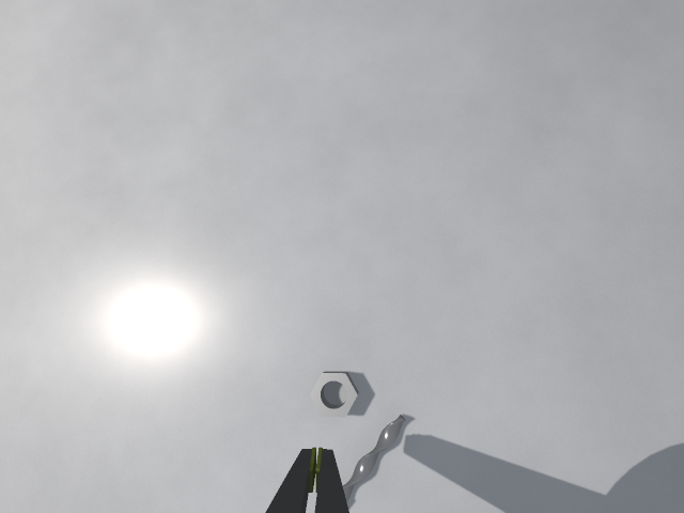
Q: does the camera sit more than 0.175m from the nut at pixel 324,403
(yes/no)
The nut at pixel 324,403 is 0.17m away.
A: No.
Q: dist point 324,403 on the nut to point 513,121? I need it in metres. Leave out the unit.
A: 0.167
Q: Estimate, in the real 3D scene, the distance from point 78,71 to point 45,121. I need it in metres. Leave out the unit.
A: 0.036
